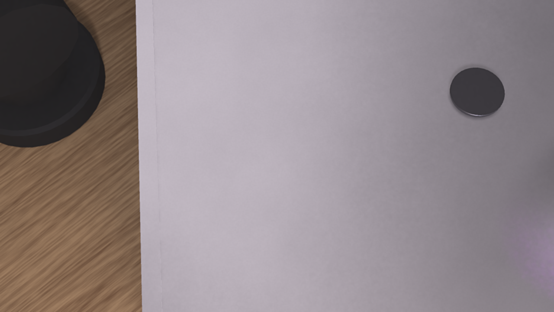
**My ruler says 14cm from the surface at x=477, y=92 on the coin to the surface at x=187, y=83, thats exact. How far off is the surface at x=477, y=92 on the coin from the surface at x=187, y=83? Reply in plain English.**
14cm, as you mentioned.

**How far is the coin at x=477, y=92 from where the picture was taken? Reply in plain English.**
Depth: 40cm.

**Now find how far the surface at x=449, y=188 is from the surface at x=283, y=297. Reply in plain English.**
9cm

